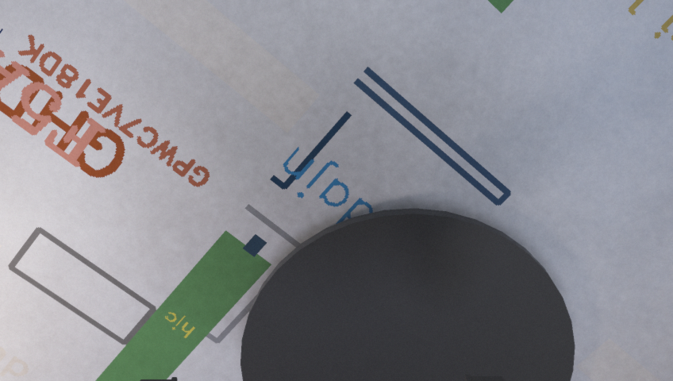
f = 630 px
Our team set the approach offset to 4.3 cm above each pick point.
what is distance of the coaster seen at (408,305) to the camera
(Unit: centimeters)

18.1

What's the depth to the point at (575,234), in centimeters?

17.7

